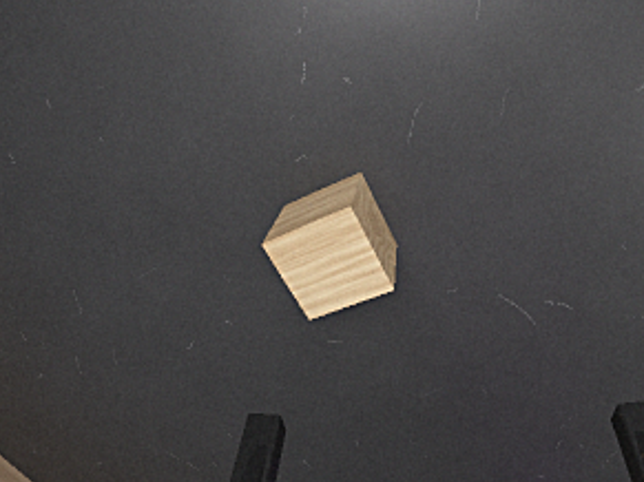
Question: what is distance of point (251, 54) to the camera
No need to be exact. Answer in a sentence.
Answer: Point (251, 54) is at a depth of 22 centimetres.

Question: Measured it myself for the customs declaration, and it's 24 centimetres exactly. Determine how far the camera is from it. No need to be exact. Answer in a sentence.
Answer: The camera is separated from point (251, 54) by 24 centimetres.

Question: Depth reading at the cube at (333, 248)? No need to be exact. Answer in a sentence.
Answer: The depth of the cube at (333, 248) is 23 centimetres.

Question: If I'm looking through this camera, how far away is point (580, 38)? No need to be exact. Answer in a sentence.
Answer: Point (580, 38) is at a depth of 20 centimetres.

